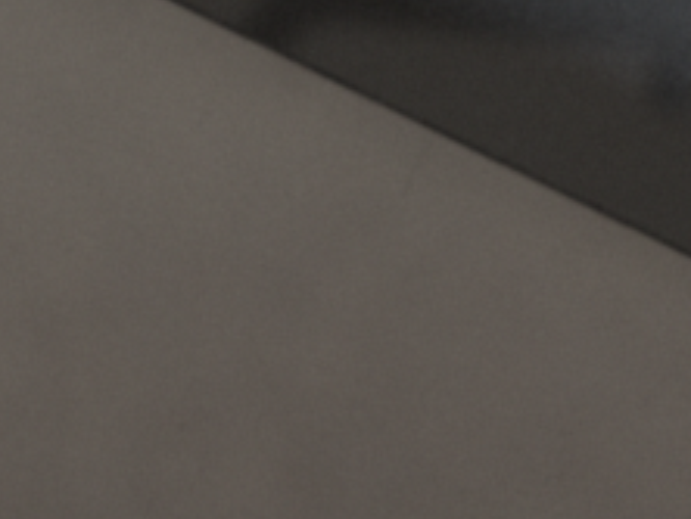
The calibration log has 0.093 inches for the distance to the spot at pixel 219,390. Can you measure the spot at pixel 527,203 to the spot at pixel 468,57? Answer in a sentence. They're about 1.4 inches apart.
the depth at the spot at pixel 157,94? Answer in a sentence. That's 6.6 inches.
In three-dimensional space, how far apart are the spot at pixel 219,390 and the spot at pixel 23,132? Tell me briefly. Roughly 2.7 inches.
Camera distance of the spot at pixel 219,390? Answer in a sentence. Roughly 8.1 inches. The 0.093 inches figure must have the wrong number or unit.
